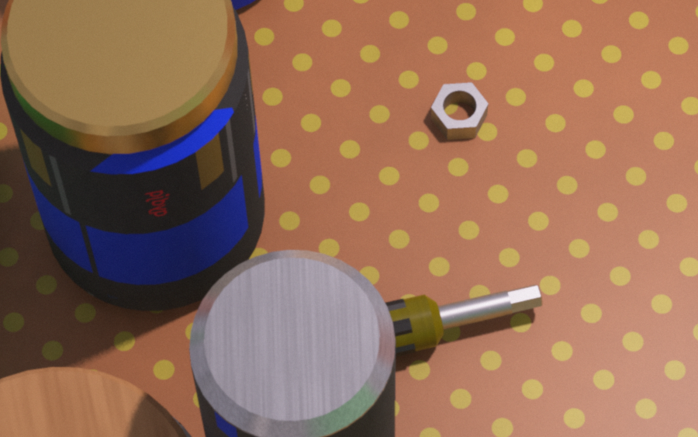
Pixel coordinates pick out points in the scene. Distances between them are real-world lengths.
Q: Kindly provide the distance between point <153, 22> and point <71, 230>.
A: 8.3 centimeters
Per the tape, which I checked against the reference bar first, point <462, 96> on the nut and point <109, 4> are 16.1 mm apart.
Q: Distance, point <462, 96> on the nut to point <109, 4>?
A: About 16.1 centimeters, going by the photo. Is 16.1 mm a typo?
